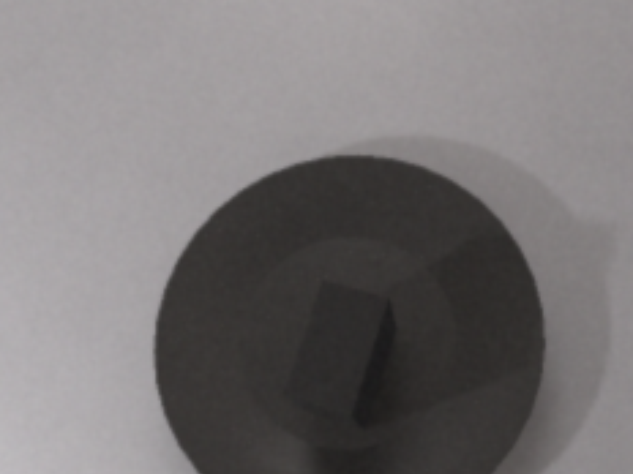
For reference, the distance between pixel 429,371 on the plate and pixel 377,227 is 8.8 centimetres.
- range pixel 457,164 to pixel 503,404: 14.4 centimetres.
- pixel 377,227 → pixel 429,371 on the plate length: 8.8 centimetres.
